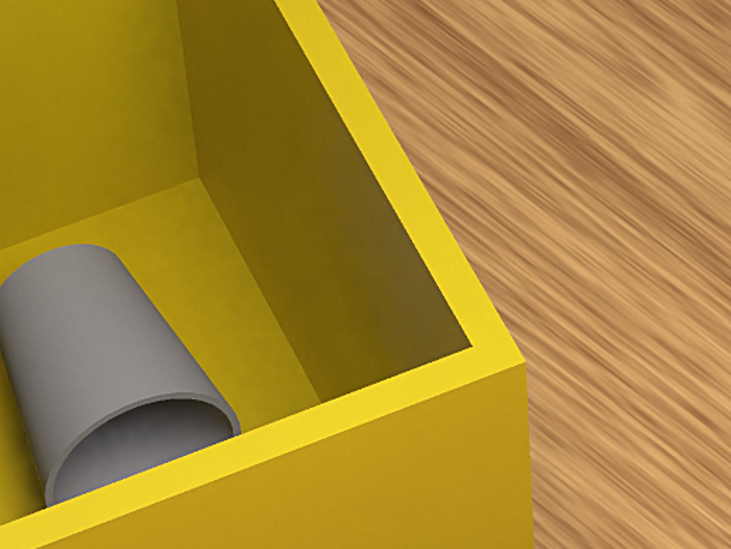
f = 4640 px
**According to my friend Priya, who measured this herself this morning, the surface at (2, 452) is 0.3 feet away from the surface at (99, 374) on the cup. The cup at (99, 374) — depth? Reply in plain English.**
Measured from the camera, the cup at (99, 374) is 5.7 feet away.

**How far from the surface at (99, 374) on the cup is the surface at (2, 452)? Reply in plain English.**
The straight-line distance between the surface at (99, 374) on the cup and the surface at (2, 452) is 0.3 feet.

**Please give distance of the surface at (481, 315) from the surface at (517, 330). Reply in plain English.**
In the real scene, the surface at (481, 315) and the surface at (517, 330) are separated by 1 foot, point to point.

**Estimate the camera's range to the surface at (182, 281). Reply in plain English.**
The surface at (182, 281) sits 6.1 feet from the camera.

